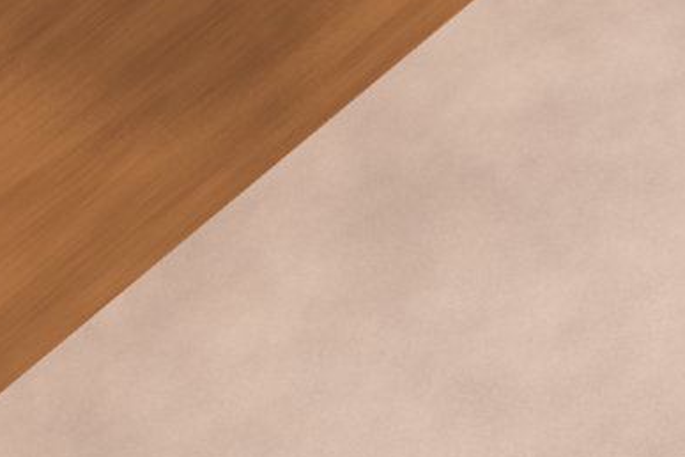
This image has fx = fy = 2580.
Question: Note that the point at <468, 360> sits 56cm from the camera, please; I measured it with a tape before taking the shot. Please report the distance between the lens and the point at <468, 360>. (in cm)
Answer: 56cm

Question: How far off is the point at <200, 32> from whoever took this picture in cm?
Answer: approx. 76.6cm

